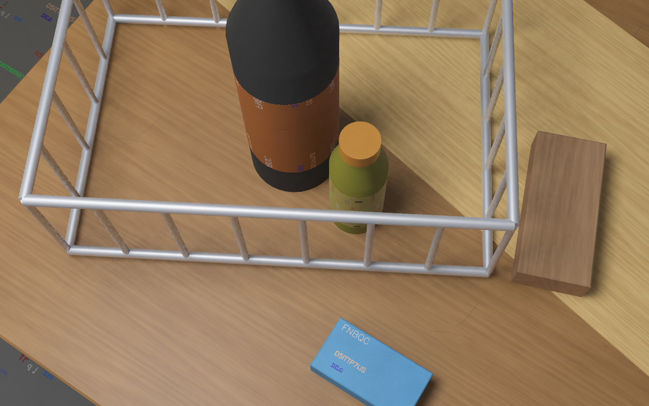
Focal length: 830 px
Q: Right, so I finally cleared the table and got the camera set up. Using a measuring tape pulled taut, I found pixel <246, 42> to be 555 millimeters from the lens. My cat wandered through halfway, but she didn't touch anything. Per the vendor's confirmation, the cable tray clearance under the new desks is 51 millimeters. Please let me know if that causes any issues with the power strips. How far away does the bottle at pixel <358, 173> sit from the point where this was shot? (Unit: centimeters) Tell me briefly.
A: 62.7cm from the camera.
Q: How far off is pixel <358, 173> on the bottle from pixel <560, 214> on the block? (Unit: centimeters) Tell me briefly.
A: Straight line: 19cm.
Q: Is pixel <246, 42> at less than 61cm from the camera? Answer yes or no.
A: Yes
